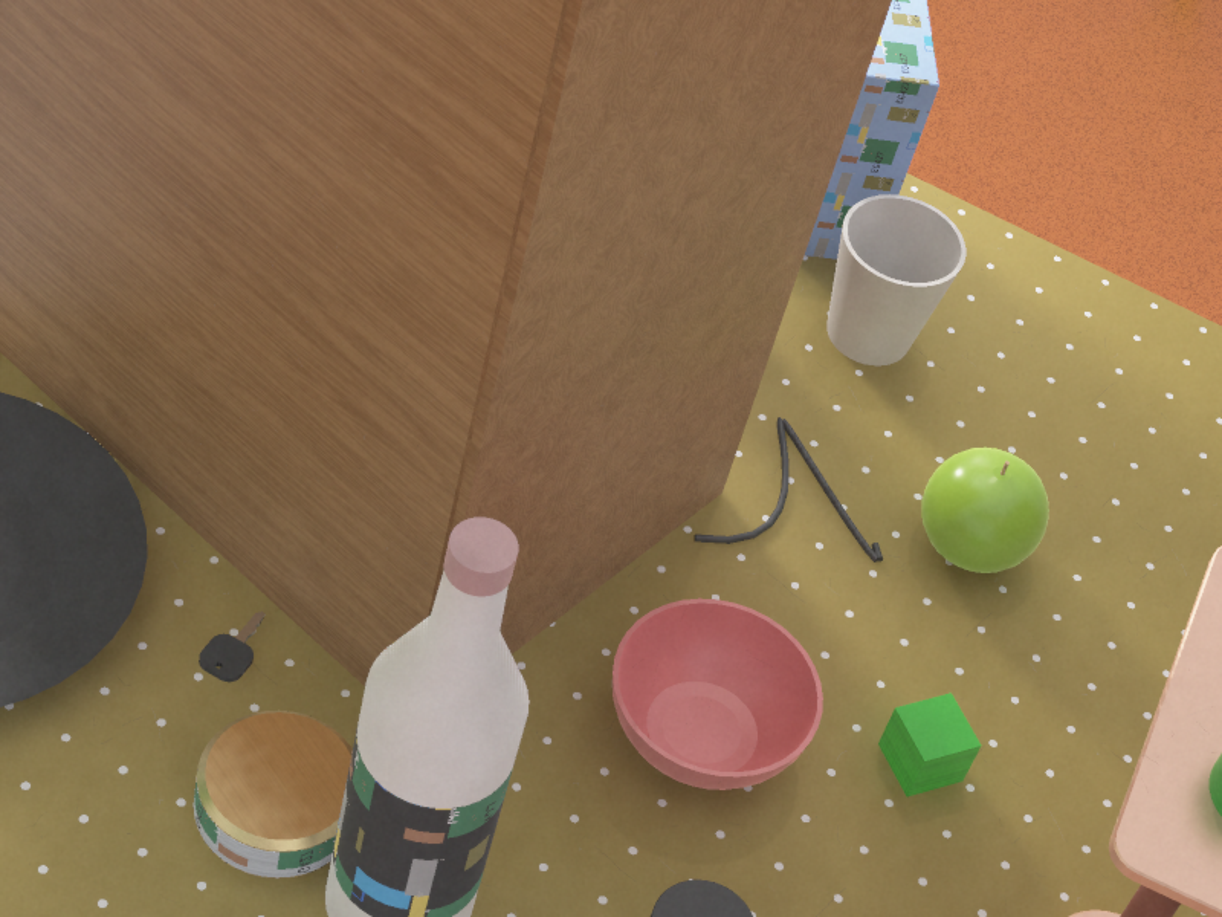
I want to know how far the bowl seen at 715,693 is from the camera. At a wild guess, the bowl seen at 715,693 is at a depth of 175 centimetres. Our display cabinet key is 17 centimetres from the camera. It's roughly 145 centimetres from the lens.
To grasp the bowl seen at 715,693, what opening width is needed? Roughly 12 centimetres.
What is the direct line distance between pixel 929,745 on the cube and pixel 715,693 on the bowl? It's about 12 centimetres.
